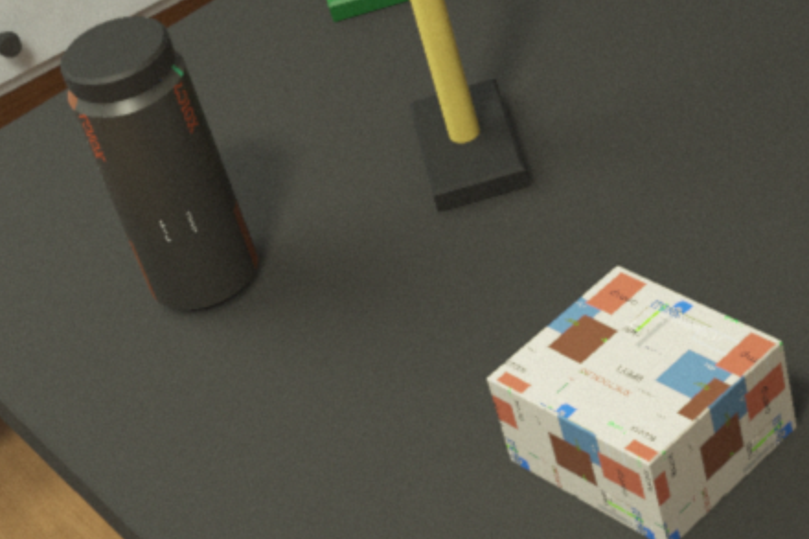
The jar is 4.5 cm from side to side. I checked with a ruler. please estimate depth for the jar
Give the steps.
Actual size = 4.5 cm (given)
Opposite edges: (104, 185), (214, 142)
Size in the image = √((214 - 104)² + (185 - 142)²) = 118 px
Focal length ≈ 2090 px
Depth = focal length × actual size / size in the image = 2090 × 4.5 / 118 = 79.7 cm
